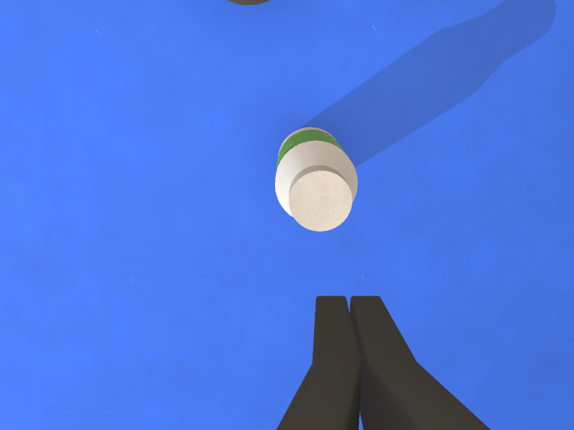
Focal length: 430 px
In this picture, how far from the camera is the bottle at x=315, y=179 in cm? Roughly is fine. Roughly 20cm.
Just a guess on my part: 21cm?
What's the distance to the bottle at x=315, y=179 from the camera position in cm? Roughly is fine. Roughly 20cm.
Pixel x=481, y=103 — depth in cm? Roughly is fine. Roughly 29cm.
